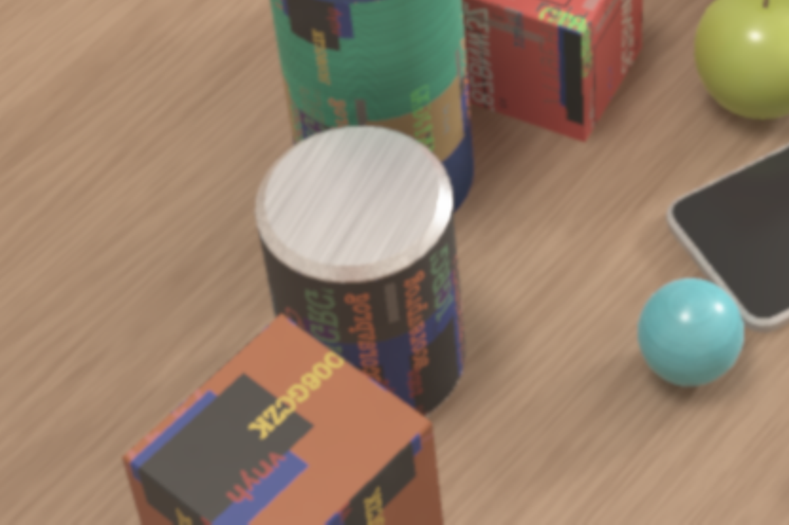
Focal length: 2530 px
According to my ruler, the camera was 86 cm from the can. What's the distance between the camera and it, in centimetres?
86 cm
